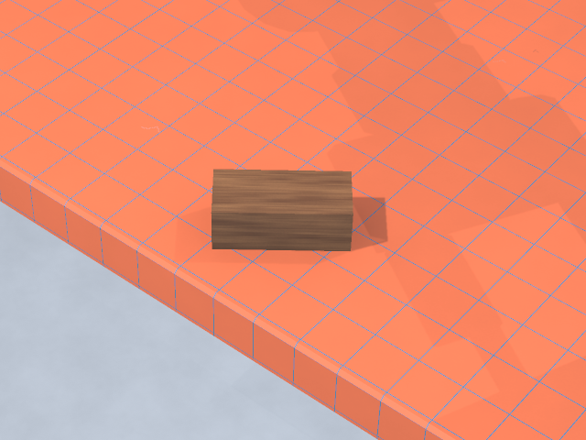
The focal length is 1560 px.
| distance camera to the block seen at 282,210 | 0.719m |
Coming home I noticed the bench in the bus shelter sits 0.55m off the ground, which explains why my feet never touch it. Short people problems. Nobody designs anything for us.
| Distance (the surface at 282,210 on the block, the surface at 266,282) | 0.034m |
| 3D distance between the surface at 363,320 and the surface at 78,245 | 0.155m |
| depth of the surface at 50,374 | 1.65m |
